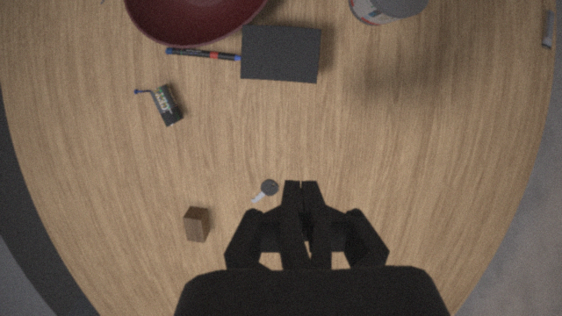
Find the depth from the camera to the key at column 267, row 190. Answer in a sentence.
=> Relative to the camera, the key at column 267, row 190 sits at a depth of 34.8 cm.
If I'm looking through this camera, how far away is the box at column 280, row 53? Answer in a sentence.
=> The distance from the camera to the box at column 280, row 53 is 21.7 cm.
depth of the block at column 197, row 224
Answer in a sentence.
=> In camera coordinates, the block at column 197, row 224 has a depth of 34.8 cm.
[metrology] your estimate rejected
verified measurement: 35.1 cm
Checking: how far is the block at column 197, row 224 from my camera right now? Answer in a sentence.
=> Measured from the camera, the block at column 197, row 224 is 35.1 cm away.
